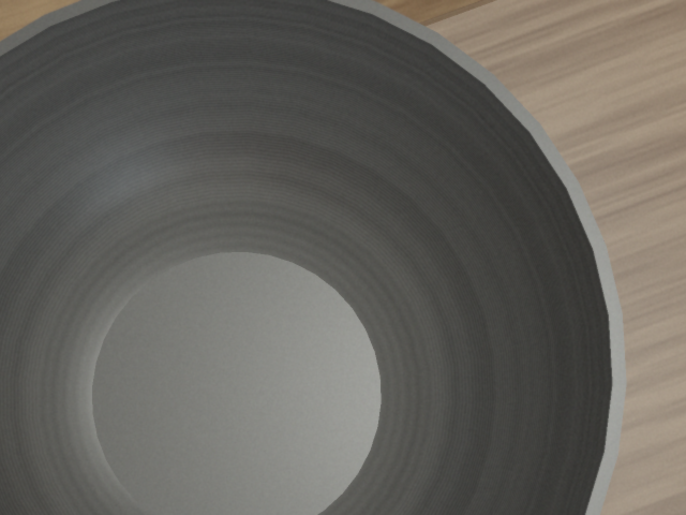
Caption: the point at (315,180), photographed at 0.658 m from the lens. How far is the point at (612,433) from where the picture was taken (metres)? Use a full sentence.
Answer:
The camera sees the point at (612,433) at a depth of 0.578 m.
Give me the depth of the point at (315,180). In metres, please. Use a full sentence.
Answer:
In camera coordinates, the point at (315,180) has a depth of 0.658 m.
